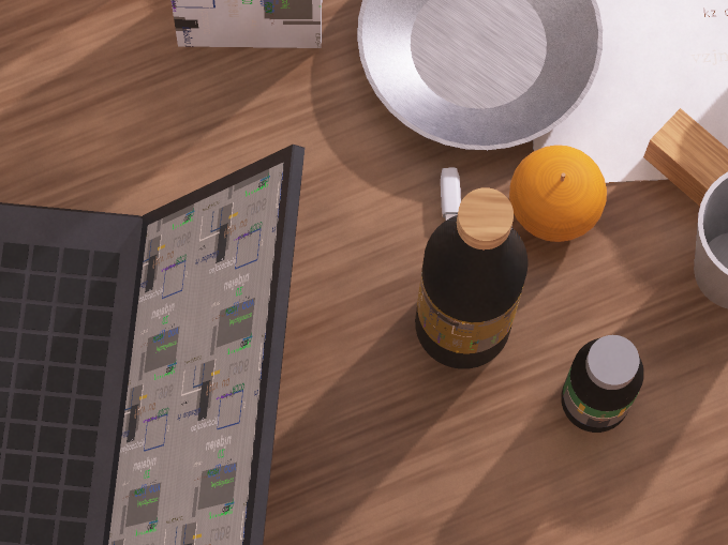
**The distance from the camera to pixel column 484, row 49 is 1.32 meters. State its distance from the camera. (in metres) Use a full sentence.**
The distance from the camera to pixel column 484, row 49 is 1.32 meters.

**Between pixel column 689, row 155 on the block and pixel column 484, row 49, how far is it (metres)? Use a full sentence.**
As the crow flies, pixel column 689, row 155 on the block to pixel column 484, row 49 is 0.12 meters.

